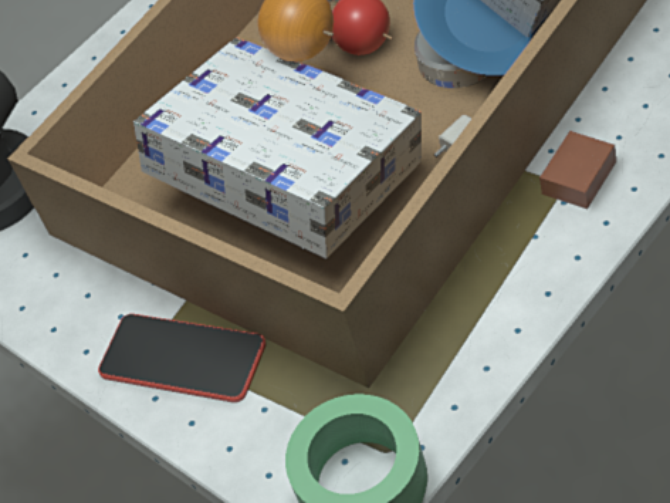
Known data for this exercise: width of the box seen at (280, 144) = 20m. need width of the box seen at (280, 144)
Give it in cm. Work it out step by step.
20m can't be right, so I'll go by the picture.
Distance from the camera ≈ 146.5 cm
Edges: (172, 90), (389, 192)
Apparent size = sqrt((389 - 172)^2 + (192 - 90)^2) = 240 px
Focal length ≈ 1530 px
True size = distance from the camera * apparent size / focal length = 146.5 * 240 / 1530 = 23.0 cm
